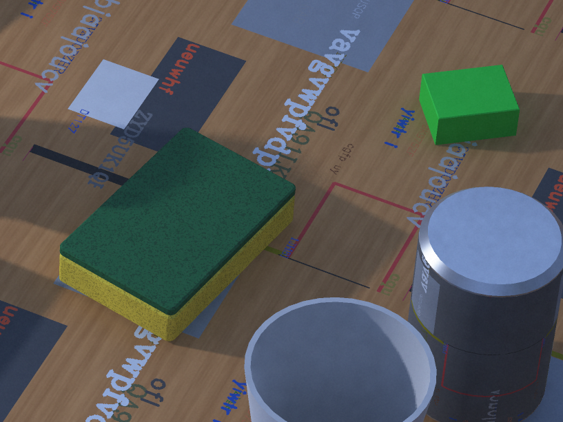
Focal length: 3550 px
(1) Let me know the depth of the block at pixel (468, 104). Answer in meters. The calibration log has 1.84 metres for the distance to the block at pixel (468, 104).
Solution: 1.84 metres
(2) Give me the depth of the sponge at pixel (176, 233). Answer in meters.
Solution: 1.76 metres
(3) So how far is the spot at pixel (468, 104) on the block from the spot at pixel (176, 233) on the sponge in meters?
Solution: 0.18 metres
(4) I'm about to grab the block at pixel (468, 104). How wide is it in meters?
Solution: 0.05 metres
